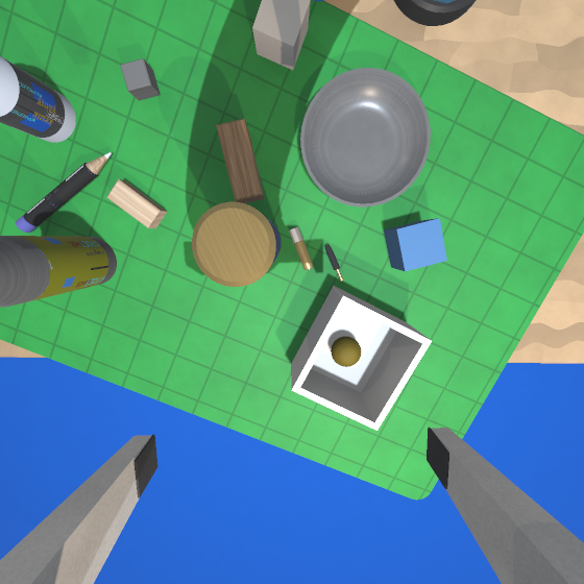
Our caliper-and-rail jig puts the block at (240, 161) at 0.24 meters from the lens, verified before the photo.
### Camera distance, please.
0.24 meters

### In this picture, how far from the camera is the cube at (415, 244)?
0.246 meters

